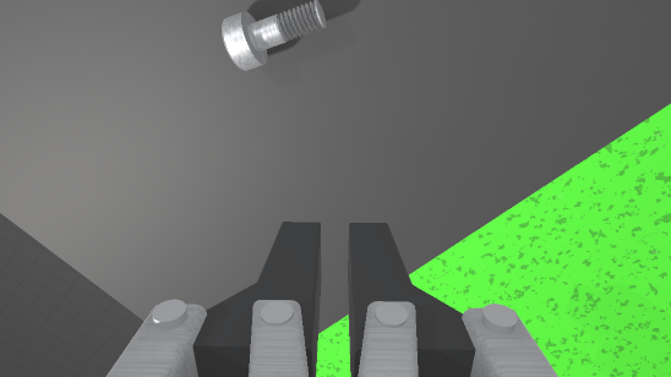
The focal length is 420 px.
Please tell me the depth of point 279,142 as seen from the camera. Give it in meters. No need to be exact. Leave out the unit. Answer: 0.21
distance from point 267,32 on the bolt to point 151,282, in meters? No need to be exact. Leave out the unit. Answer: 0.18
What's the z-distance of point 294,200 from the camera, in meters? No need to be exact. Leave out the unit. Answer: 0.23
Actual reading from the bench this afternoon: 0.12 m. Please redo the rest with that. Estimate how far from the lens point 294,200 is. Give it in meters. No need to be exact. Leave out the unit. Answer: 0.12
